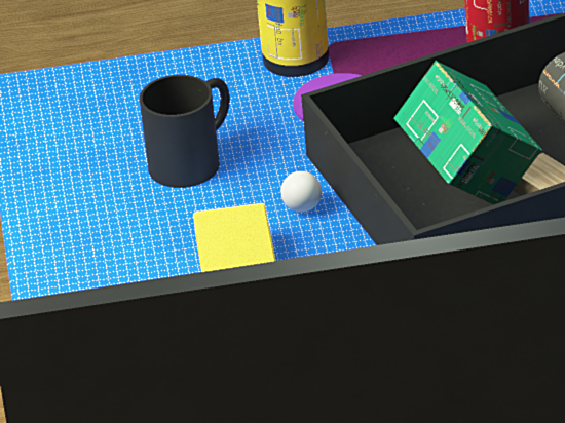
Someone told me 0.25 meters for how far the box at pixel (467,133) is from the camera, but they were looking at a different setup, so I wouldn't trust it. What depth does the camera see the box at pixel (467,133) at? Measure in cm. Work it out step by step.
Physical size ≈ 14.3 cm
Edges: (420, 81), (513, 187)
Size in the image = √((513 - 420)² + (187 - 81)²) = 141 px
Focal length ≈ 3360 px
Distance = focal length · physical size / size in the image = 3360 · 14.3 / 141 = 340.8 cm
